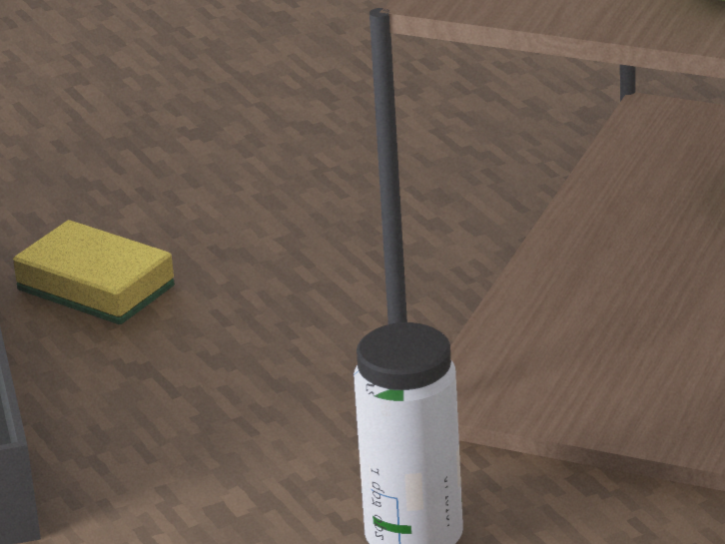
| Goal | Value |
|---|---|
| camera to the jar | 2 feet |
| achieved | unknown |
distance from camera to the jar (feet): 6
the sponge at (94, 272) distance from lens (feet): 7
